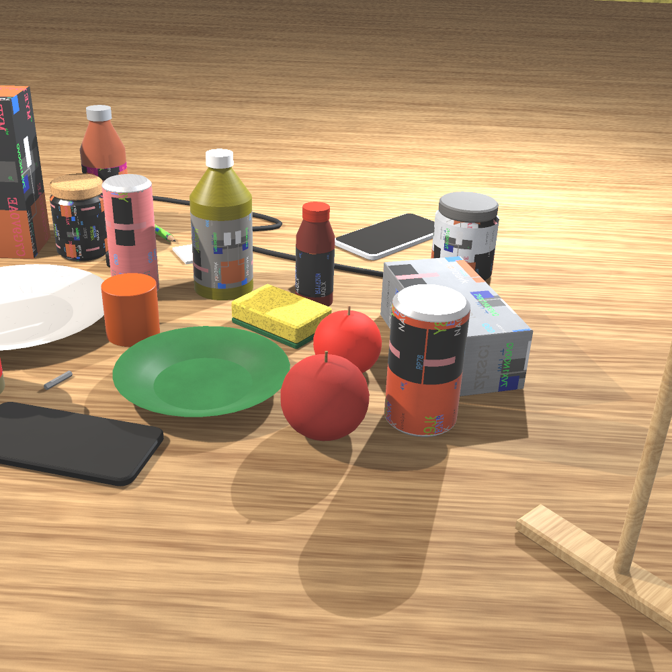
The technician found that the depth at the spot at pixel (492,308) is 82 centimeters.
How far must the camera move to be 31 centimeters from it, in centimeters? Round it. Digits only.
51

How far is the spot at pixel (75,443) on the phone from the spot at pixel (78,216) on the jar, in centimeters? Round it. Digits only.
40

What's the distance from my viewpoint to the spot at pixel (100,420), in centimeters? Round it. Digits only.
73

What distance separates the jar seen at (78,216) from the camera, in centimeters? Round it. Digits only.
101

